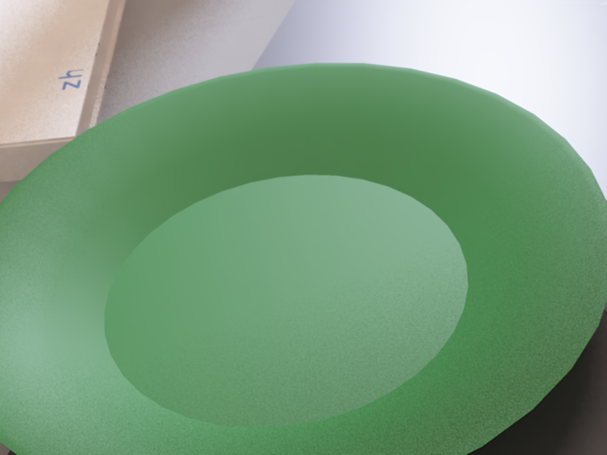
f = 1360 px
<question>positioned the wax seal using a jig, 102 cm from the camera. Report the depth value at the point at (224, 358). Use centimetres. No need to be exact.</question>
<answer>36</answer>
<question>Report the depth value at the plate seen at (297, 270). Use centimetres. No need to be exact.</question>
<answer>38</answer>
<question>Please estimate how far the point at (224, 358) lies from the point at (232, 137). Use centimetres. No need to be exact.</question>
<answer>9</answer>
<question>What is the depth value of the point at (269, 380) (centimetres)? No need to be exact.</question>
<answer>35</answer>
